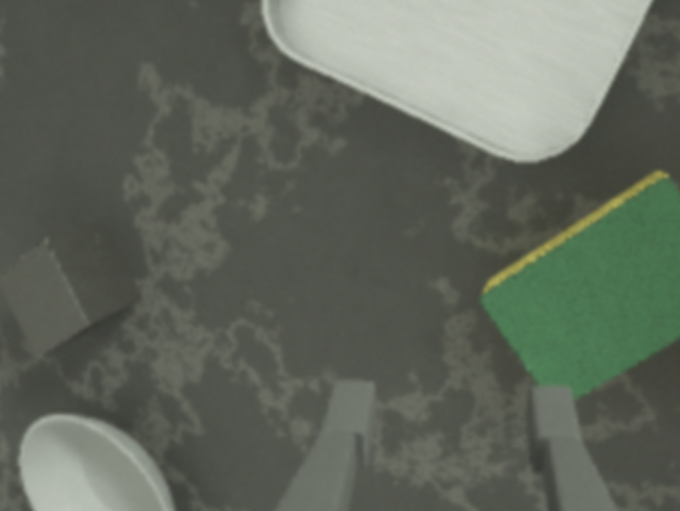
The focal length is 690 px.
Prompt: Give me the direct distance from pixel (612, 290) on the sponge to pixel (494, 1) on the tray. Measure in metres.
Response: 0.149 metres

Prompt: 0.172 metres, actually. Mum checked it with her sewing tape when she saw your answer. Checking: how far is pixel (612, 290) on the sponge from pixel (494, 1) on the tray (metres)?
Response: 0.172 metres

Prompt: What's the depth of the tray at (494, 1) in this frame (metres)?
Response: 0.359 metres

